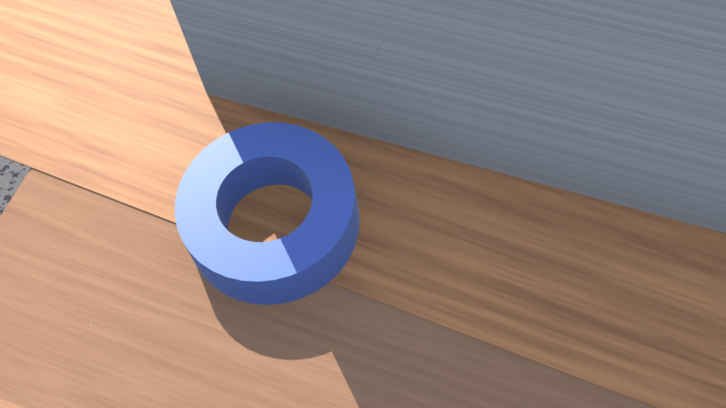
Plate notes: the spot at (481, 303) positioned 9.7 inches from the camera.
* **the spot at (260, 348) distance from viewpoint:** 9.7 inches.
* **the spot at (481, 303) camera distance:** 9.7 inches.
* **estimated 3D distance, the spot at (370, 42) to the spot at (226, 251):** 2.6 inches.
